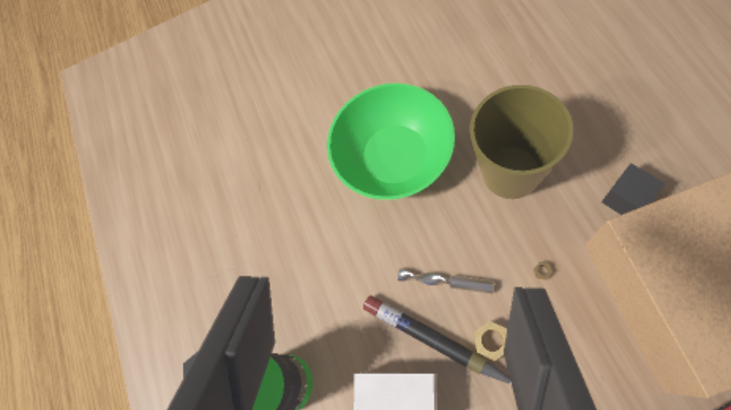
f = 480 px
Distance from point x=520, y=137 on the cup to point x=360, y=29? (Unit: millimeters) approximately 211 mm
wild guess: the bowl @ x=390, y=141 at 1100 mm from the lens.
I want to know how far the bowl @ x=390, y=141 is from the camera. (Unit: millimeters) approximately 450 mm
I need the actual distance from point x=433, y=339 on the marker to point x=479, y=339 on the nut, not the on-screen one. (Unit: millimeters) approximately 35 mm
